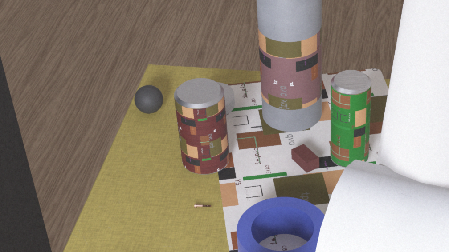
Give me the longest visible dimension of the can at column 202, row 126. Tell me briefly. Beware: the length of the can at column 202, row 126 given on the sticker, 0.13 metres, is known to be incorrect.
Somewhere around 0.133 metres.
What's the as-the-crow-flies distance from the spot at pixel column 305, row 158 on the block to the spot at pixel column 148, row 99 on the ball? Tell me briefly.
I'd say 0.259 metres.
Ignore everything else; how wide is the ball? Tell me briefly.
The ball: about 0.042 metres.
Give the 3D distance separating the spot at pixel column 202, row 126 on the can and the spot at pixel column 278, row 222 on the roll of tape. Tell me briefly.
Roughly 0.165 metres.
